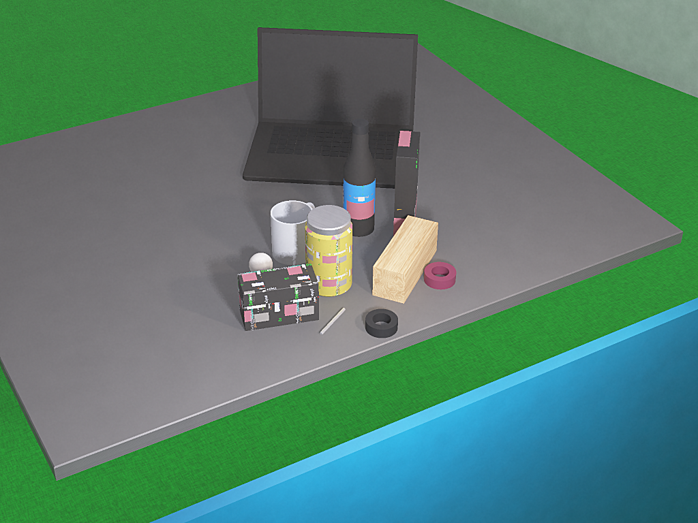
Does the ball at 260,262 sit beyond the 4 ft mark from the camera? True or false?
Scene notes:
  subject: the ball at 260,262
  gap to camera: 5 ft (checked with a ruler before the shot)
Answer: True
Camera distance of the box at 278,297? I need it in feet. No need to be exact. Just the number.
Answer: 5
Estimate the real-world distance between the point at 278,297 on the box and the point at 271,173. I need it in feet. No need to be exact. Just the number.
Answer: 1
